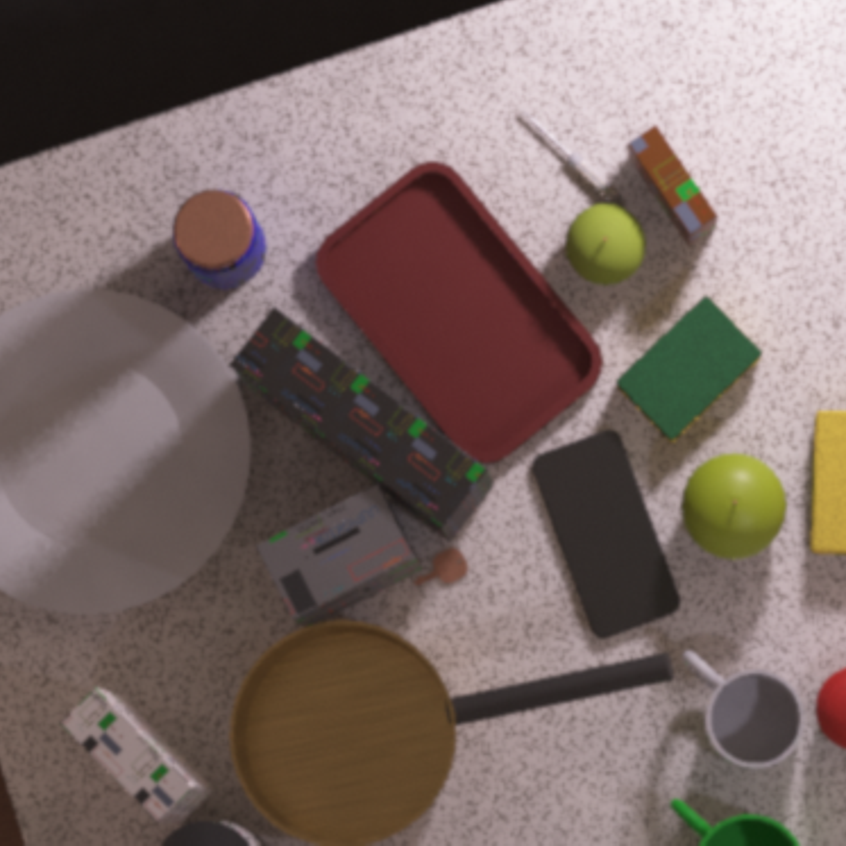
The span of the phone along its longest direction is 15 cm.
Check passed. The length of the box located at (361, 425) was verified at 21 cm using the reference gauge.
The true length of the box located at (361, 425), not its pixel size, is 21 cm.
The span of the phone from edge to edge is 7 cm.
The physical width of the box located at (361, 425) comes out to 6 cm.
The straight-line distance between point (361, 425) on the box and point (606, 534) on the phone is 26 cm.
